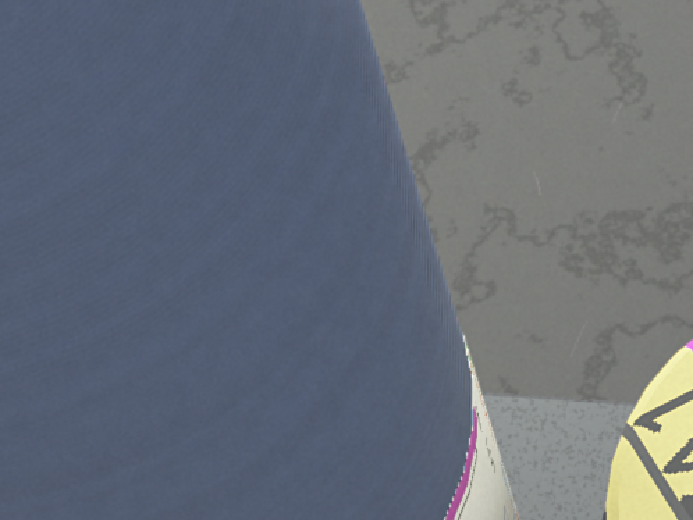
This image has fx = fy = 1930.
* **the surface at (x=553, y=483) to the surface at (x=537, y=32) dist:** 978 millimeters
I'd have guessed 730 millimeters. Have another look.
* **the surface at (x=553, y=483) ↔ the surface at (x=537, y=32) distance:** 978 millimeters
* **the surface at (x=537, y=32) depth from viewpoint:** 1391 millimeters
